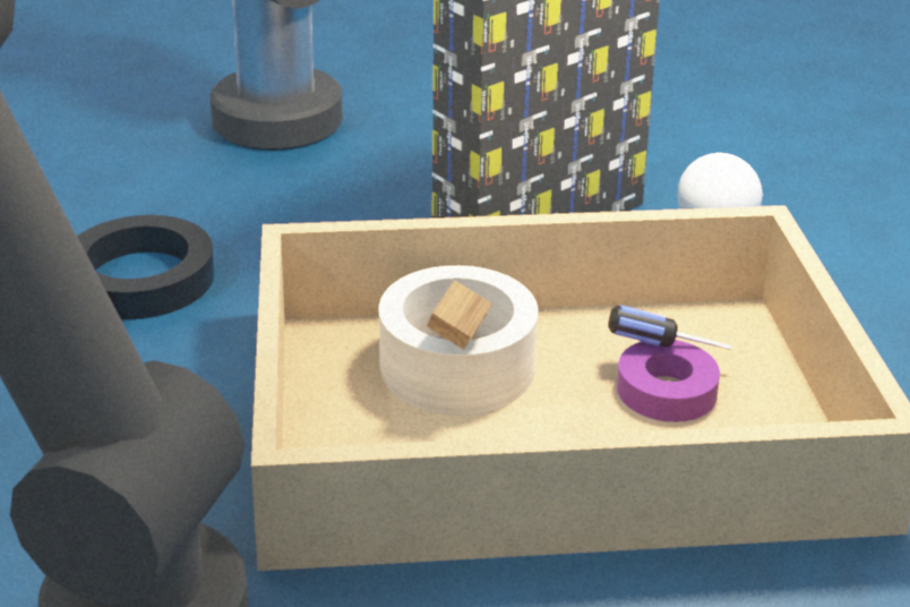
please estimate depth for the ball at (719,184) 109.7 centimeters
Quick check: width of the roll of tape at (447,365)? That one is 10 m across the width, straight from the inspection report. Roughly 10.3 centimeters. The 10 m figure must have the wrong number or unit.
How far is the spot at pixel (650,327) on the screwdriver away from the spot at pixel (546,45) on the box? 22.2 centimeters
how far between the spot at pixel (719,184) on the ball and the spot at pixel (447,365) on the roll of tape 30.7 centimeters
